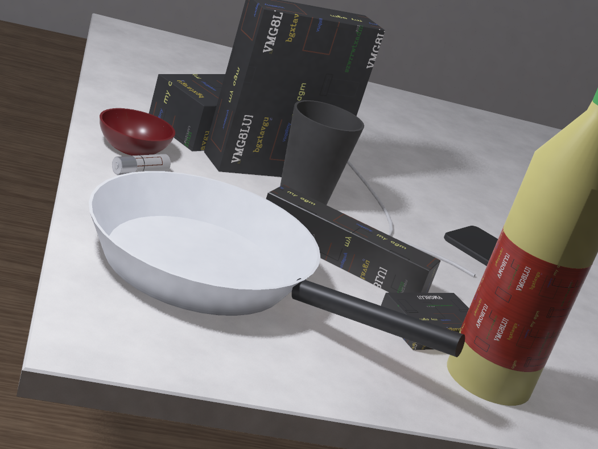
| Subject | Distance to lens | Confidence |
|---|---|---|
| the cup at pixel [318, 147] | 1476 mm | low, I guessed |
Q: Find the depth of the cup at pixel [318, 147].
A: 1226 mm
